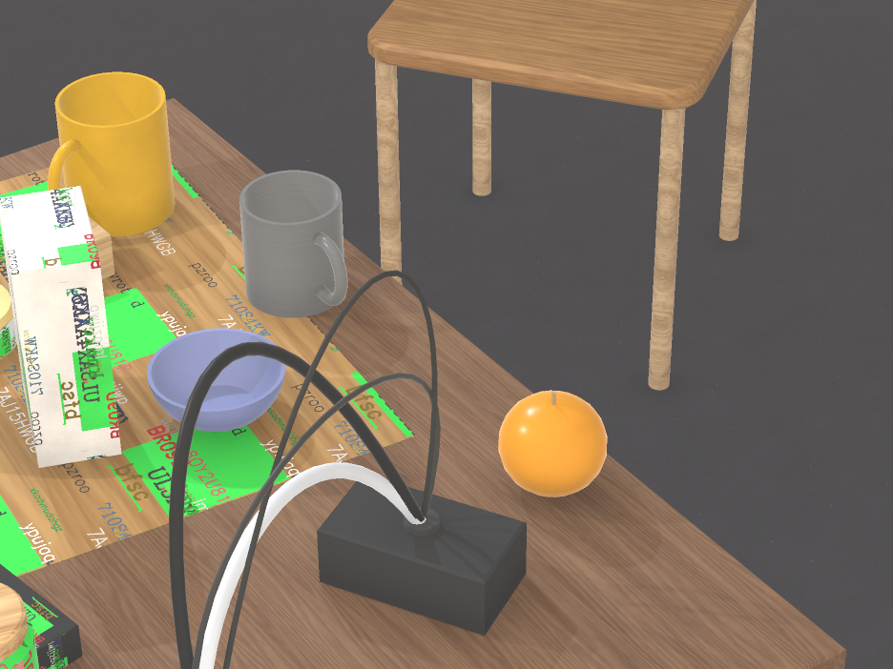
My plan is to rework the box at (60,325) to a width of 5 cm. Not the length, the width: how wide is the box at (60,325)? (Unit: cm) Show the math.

Depth ≈ 161.0 cm
Edges: (15, 333), (106, 320)
Size in pixels = sqrt((106 - 15)^2 + (333 - 320)^2) = 92 px
Focal length ≈ 2320 px
True size = depth * size in pixels / focal length = 161.0 * 92 / 2320 = 6.4 cm
